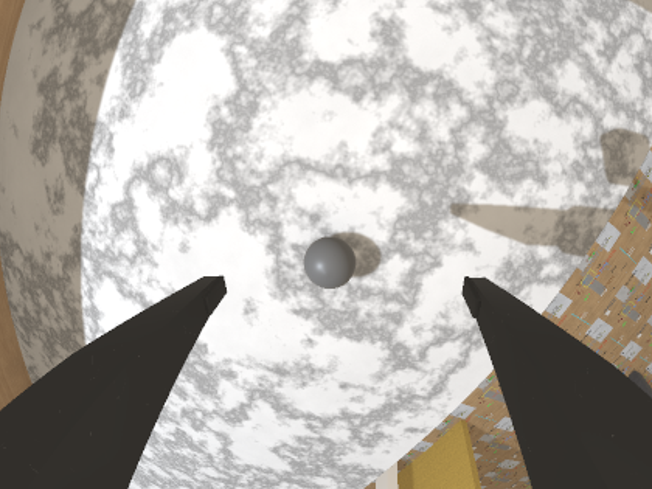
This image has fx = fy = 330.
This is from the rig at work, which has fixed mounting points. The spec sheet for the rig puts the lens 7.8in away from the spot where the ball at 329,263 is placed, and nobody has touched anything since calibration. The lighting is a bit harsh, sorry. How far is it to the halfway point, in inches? 3.9in.
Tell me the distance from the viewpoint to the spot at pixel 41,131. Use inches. 8.9in.
